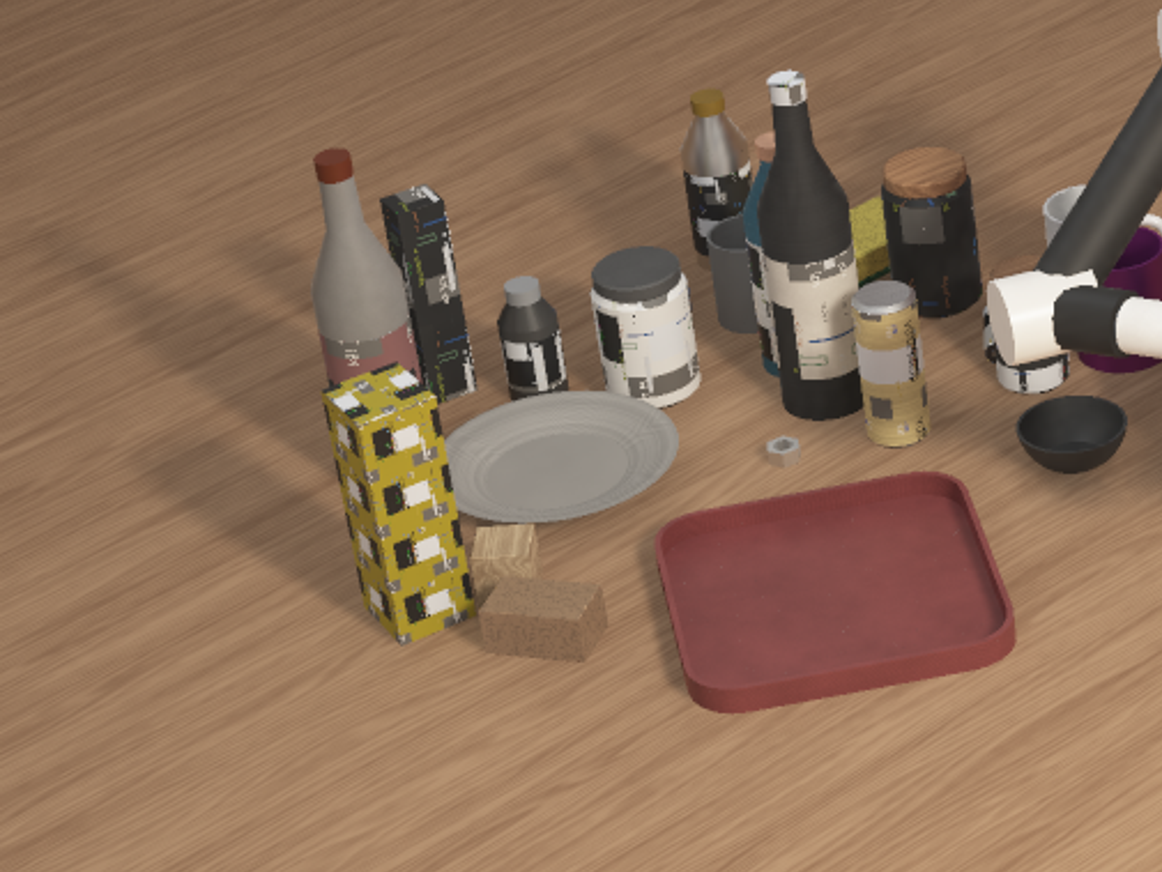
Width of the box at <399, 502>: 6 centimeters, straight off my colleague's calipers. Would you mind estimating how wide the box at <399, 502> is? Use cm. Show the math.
Physical size = 6.0 cm (as stated)
No estimate is needed, so the answer is 6.0 cm.
